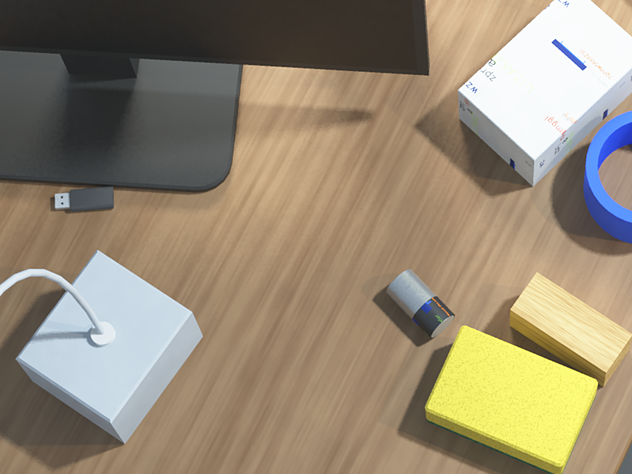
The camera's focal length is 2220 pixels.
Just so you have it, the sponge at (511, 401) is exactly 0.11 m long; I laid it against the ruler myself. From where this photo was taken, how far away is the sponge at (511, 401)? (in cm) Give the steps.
Actual size = 11.0 cm (your figure)
Edges: (441, 371), (580, 430)
Apparent size = sqrt((580 - 441)^2 + (430 - 371)^2) = 151 px
Depth = focal length * actual size / apparent size = 2220 * 11.0 / 151 = 161.7 cm
